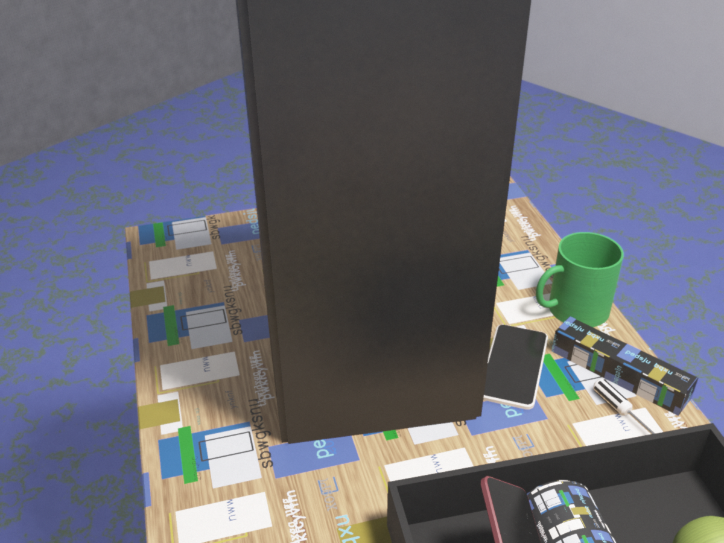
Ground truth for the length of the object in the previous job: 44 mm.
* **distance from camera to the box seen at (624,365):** 1051 mm
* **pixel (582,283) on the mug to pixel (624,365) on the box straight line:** 131 mm
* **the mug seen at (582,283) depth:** 1122 mm
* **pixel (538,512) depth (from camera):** 825 mm
